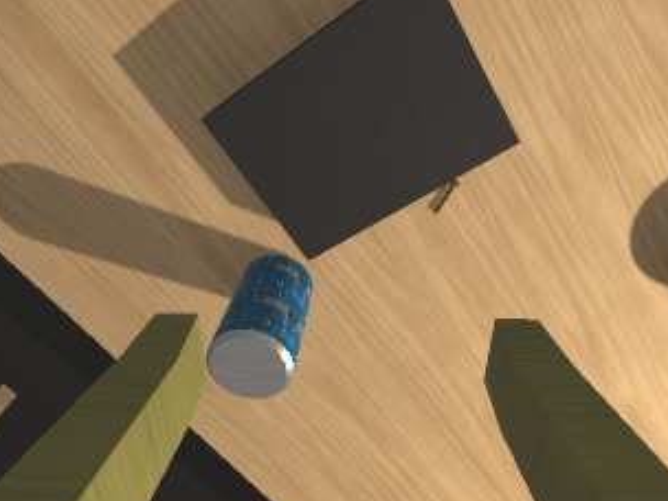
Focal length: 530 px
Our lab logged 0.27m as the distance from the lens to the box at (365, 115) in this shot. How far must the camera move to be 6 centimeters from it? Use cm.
21 centimeters
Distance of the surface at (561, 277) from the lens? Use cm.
33.9 centimeters
